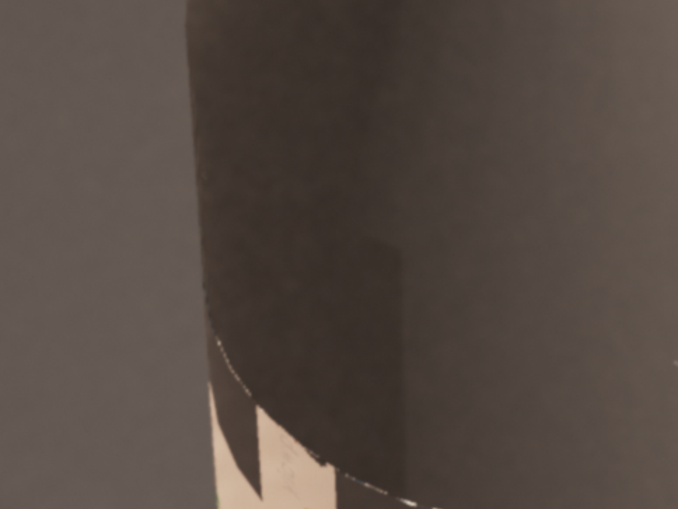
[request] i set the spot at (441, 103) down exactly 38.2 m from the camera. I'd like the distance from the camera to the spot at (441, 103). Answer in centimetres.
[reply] 38.2 m can't be right. It looks like about 38.2 cm.
